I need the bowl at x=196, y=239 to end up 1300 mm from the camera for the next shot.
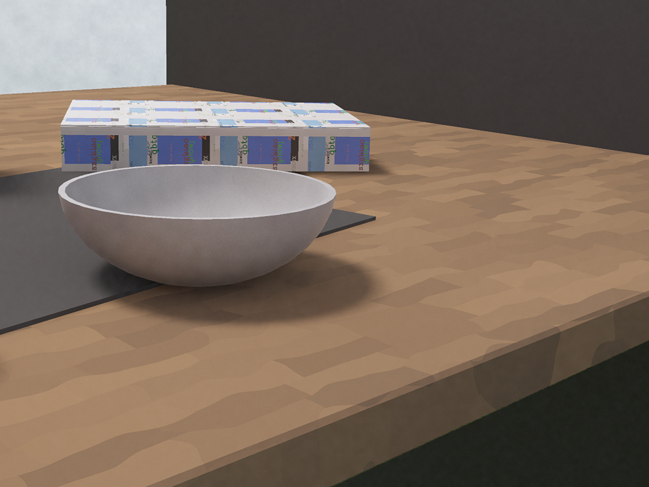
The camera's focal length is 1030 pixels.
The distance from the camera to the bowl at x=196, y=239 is 443 mm.
